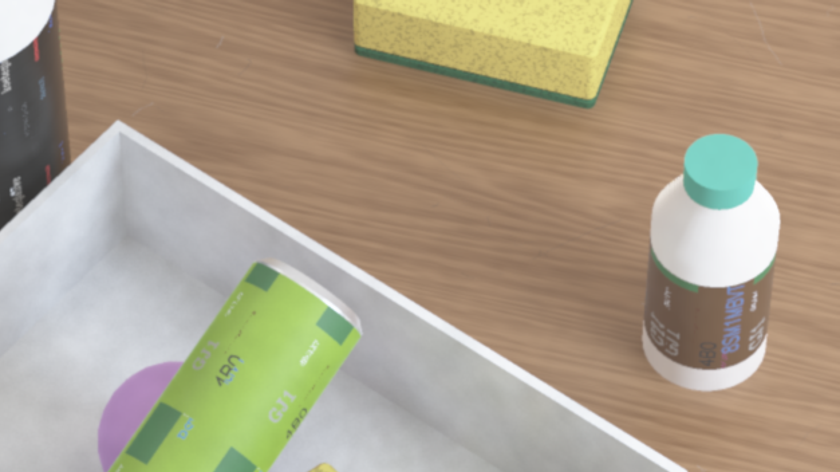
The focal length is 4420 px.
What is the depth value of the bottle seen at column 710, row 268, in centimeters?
183 centimeters.
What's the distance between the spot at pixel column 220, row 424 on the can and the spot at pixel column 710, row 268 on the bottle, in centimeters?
22 centimeters.
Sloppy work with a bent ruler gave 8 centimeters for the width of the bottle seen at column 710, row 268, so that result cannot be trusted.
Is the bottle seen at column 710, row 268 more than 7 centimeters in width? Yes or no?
No.
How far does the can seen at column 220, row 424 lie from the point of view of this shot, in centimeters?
176 centimeters.
